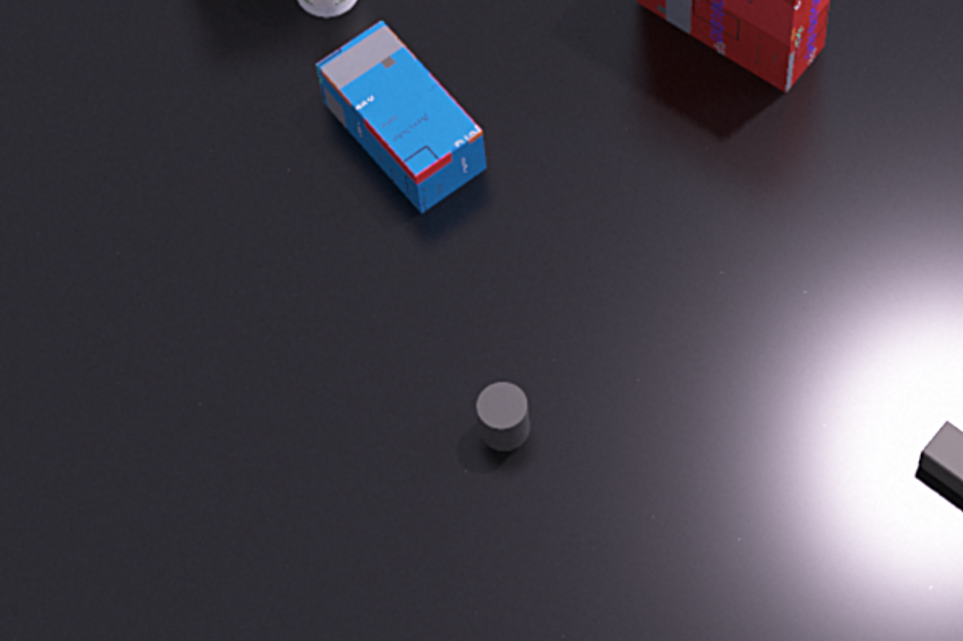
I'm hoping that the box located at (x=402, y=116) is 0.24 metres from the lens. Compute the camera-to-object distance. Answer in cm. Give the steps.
Real span ≈ 8.3 cm
Edge pixels: (364, 148), (437, 83)
Span in pixels = √((437 - 364)² + (148 - 83)²) = 98 px
Focal length ≈ 2520 px
Distance from the camera = focal length · real span / span in pixels = 2520 · 8.3 / 98 = 213.4 cm
